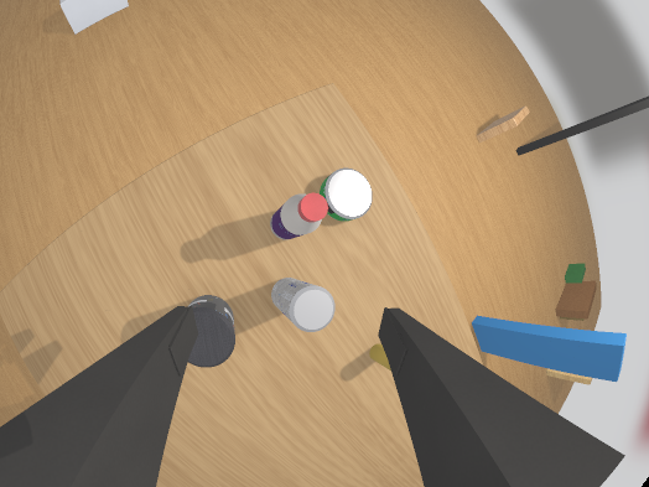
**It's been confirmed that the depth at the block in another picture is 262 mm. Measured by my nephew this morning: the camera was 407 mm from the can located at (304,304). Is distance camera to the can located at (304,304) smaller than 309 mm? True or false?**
False.

